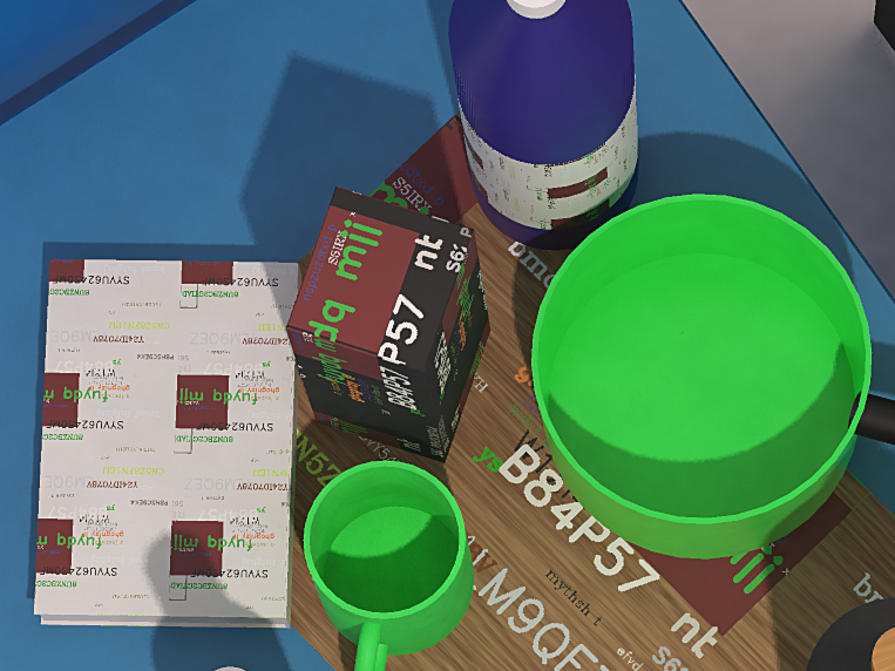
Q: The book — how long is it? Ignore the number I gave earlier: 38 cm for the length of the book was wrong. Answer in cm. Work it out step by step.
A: Distance from the camera ≈ 251.0 cm
Opposite edges: (162, 626), (174, 260)
Apparent span = √((174 − 162)² + (626 − 260)²) = 366 px
Focal length ≈ 4900 px
True span = distance from the camera × apparent span / focal length = 251.0 × 366 / 4900 = 18.7 cm
